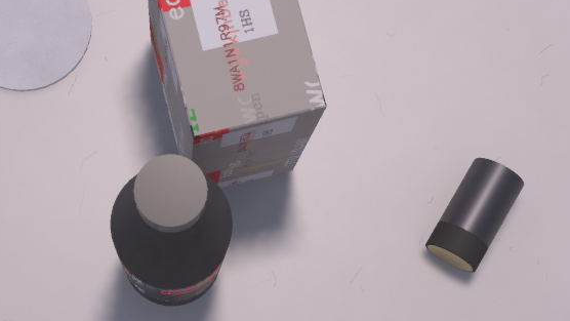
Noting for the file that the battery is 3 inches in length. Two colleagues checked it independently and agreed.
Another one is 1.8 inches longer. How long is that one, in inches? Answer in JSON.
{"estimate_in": 4.8}
